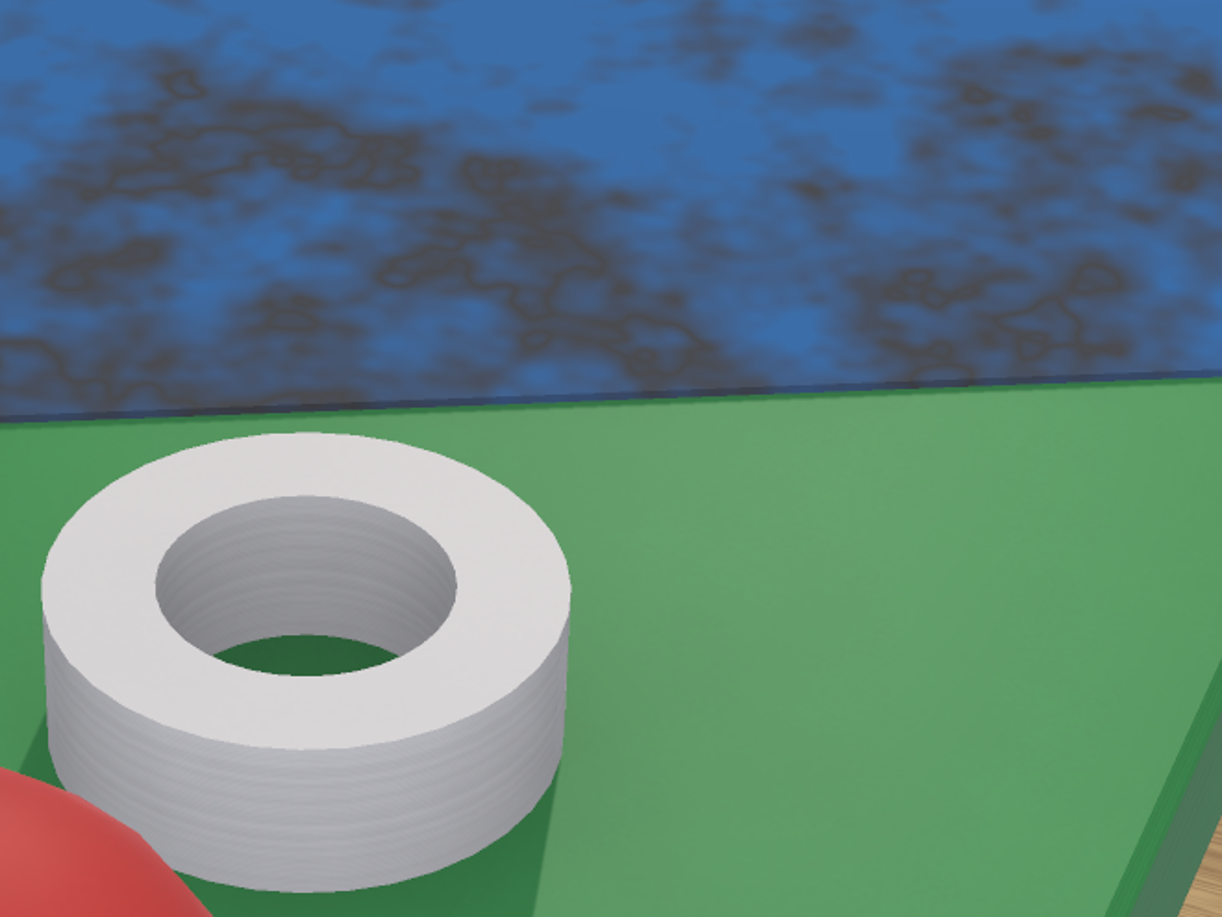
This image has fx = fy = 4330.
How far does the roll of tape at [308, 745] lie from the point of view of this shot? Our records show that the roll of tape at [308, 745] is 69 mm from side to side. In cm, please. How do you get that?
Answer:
True size ≈ 6.9 cm, as given
Endpoints: (45, 672), (566, 652)
Size in the image = sqrt((566 - 45)^2 + (672 - 652)^2) = 521 px
Depth = focal length * true size / size in the image = 4330 * 6.9 / 521 = 57.3 cm
